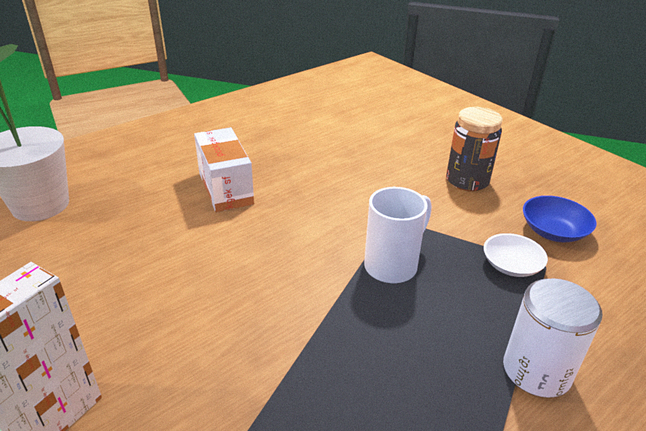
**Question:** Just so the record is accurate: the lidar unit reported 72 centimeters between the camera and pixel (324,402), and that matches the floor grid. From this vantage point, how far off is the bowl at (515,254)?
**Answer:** 95.8 centimeters

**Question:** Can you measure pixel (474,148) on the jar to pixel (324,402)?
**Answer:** 58.3 centimeters

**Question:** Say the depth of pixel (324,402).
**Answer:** 72 centimeters

